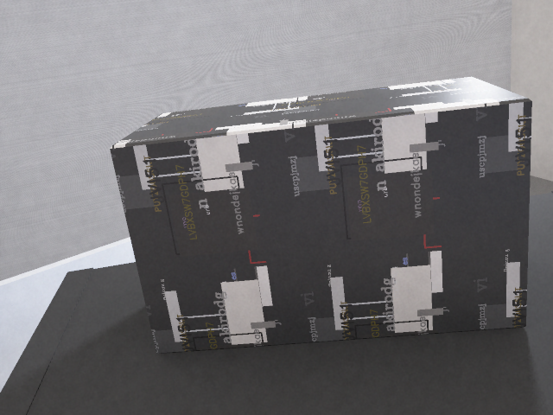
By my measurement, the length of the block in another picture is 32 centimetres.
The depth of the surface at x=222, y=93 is 310.1 centimetres.
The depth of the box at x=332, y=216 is 16.9 centimetres.
